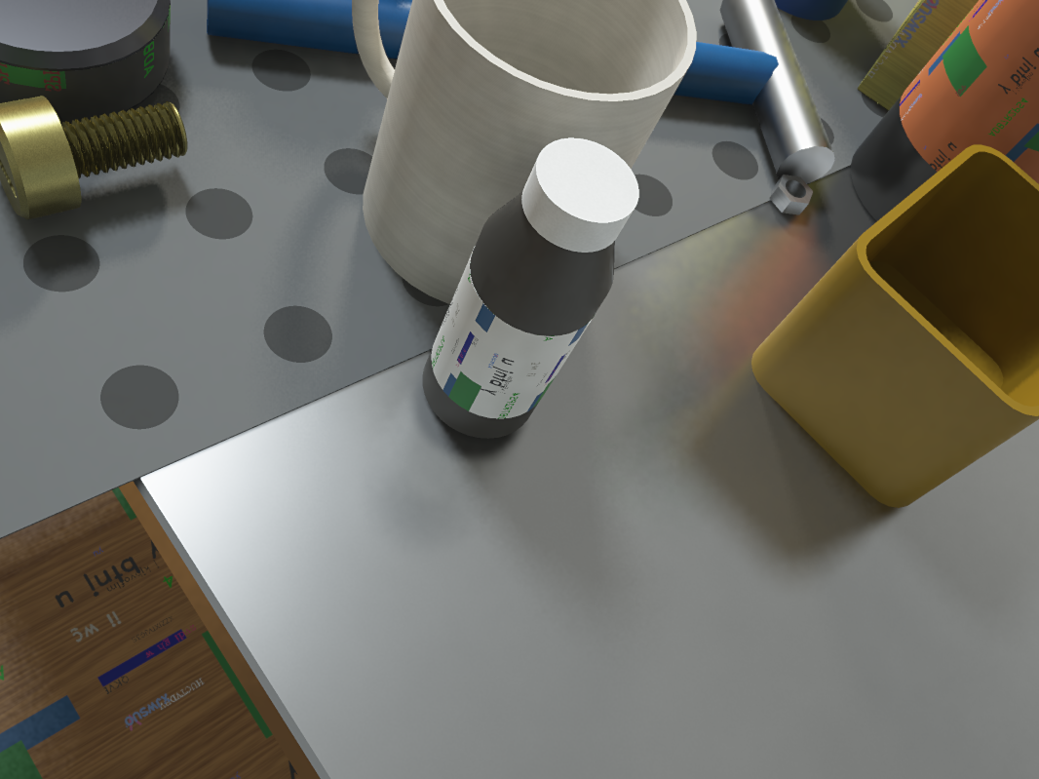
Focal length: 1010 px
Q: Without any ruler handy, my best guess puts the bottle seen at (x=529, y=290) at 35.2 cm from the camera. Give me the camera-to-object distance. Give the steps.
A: Actual size ~ 4.0 cm
Endpoints: (469, 261), (593, 316)
Apparent size = sqrt((593 - 469)**2 + (316 - 261)**2) = 136 px
Depth = focal length * actual size / apparent size = 1010 * 4.0 / 136 = 29.7 cm
